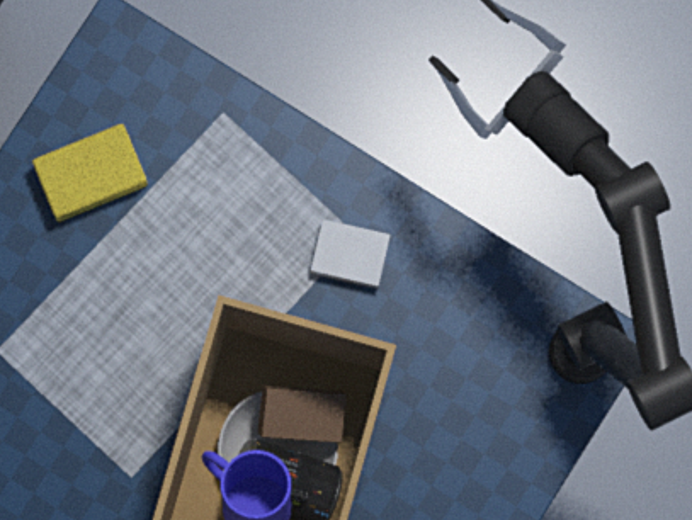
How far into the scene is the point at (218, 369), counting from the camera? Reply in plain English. 3.88 m.
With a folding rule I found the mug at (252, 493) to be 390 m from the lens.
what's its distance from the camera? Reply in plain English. I think there's been a mix-up: it looks like 3.72 m, not 390 m.
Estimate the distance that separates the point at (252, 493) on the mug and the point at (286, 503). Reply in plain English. Looks like 0.09 m.
